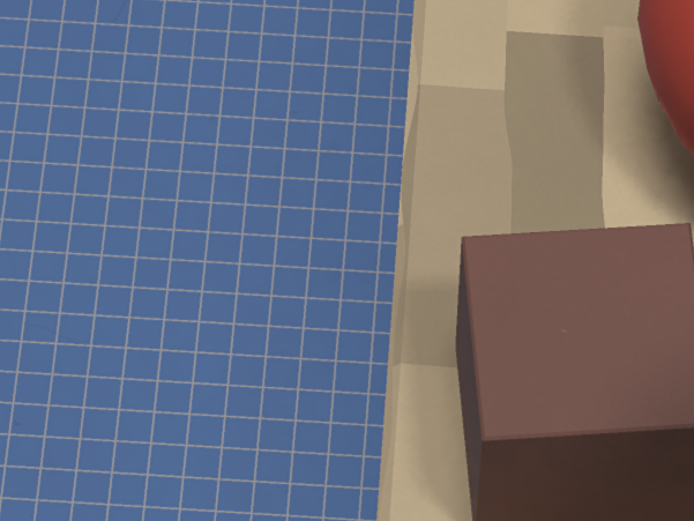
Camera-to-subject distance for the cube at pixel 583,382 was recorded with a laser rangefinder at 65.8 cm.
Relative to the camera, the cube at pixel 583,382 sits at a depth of 65.8 cm.
